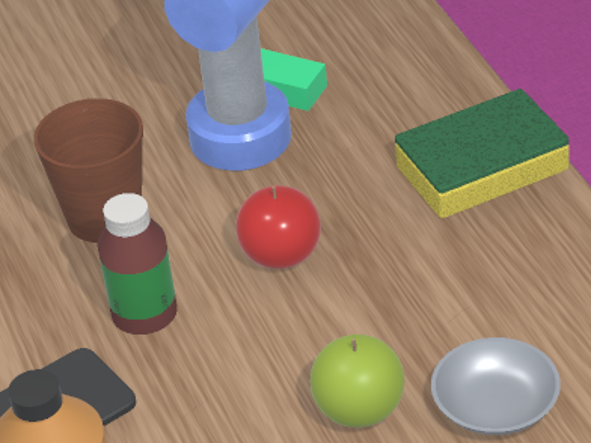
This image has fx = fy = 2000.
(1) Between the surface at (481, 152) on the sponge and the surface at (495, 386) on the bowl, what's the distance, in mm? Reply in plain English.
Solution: The Euclidean distance from the surface at (481, 152) on the sponge to the surface at (495, 386) on the bowl measures 214 millimetres.
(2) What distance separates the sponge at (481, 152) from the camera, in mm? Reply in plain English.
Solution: The camera is separated from the sponge at (481, 152) by 1482 millimetres.
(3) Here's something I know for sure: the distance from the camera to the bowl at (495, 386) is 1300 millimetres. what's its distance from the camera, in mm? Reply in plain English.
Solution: The z-distance from the camera to the bowl at (495, 386) is 1300 millimetres.
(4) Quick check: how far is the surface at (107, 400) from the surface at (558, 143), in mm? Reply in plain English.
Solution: Going straight from the surface at (107, 400) to the surface at (558, 143) covers 377 millimetres.
